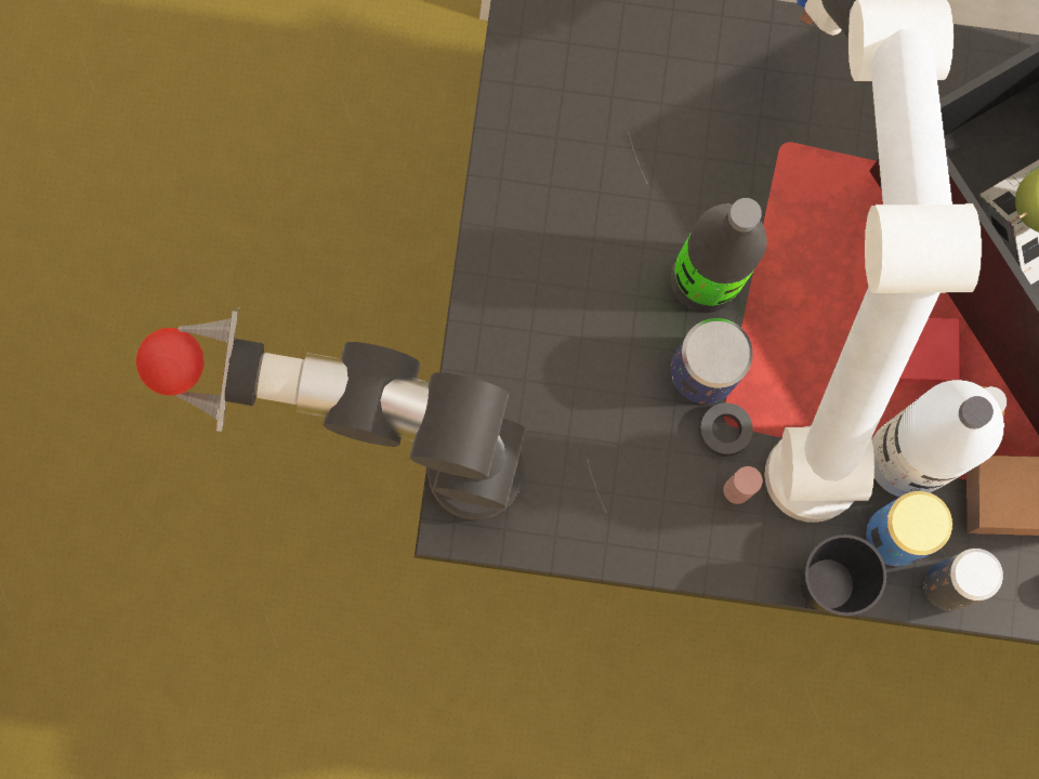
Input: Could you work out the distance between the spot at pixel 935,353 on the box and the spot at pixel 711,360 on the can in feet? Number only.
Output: 0.9
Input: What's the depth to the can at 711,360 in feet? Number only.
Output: 8.6
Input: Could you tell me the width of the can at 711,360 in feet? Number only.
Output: 0.2
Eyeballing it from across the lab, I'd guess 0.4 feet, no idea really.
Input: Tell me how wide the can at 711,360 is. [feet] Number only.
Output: 0.2
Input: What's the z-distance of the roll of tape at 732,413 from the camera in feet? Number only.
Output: 8.9
